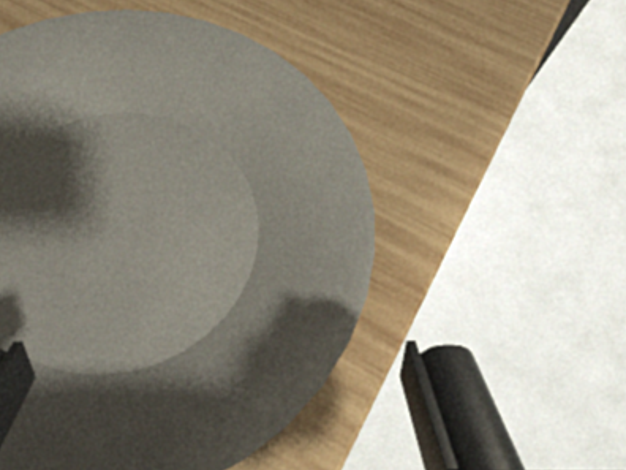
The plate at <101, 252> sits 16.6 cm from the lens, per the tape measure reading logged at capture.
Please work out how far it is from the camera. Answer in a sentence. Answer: That's 16.6 cm.
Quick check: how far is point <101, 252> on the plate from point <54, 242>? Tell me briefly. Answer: Straight line: 1.6 cm.
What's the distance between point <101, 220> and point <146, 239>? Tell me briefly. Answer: 1.7 cm
